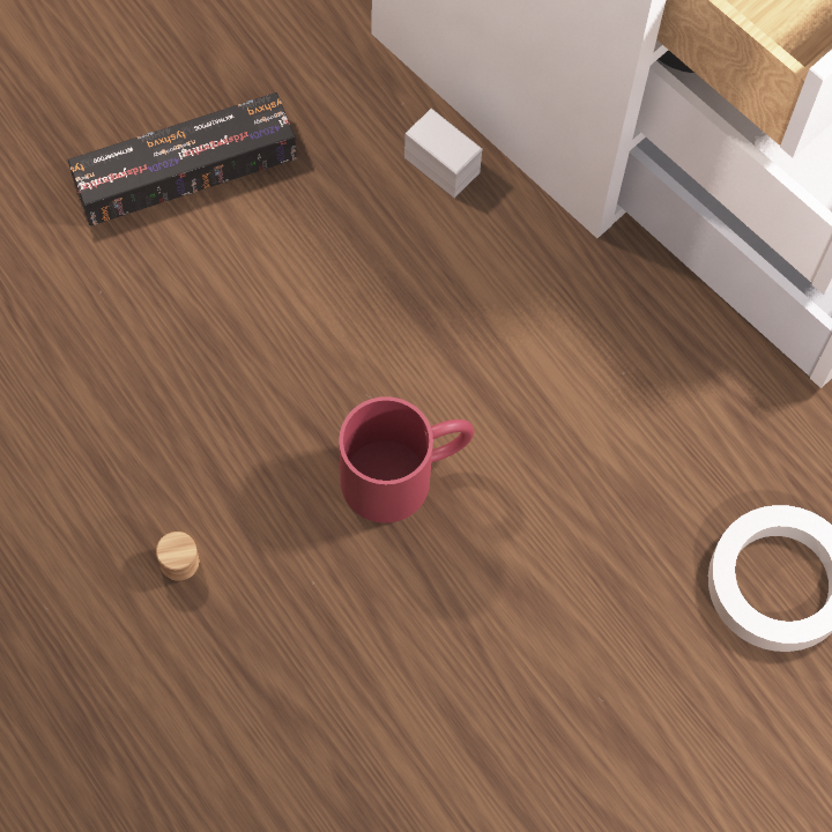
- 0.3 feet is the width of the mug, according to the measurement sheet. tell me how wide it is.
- 0.3 feet
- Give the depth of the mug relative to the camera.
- 6.1 feet
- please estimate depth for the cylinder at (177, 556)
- 5.9 feet
